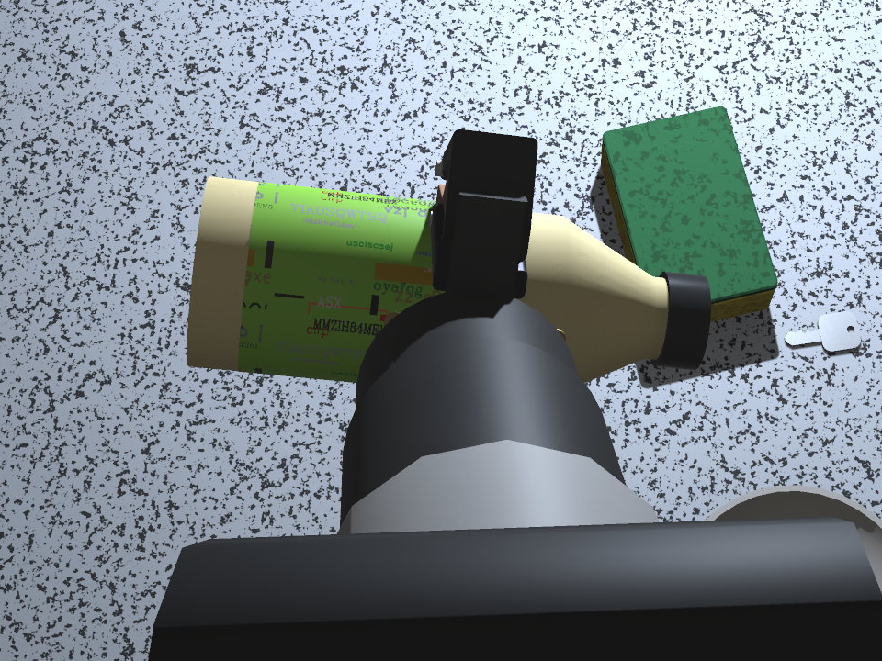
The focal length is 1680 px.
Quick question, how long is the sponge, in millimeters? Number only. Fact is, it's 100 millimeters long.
100
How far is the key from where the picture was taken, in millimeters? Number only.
806
